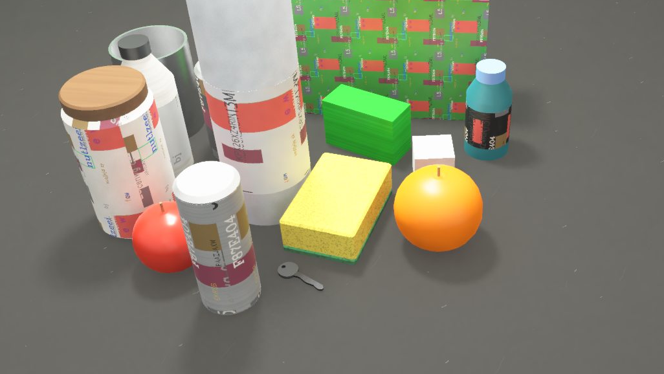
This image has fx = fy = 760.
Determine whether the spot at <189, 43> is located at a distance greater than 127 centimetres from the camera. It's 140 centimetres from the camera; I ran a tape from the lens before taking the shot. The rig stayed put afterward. Yes
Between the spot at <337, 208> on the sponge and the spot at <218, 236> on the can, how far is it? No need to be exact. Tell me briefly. 19 centimetres
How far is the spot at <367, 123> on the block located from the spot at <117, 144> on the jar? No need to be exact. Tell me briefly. Straight line: 34 centimetres.
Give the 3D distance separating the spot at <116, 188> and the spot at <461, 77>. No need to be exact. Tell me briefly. Straight line: 50 centimetres.
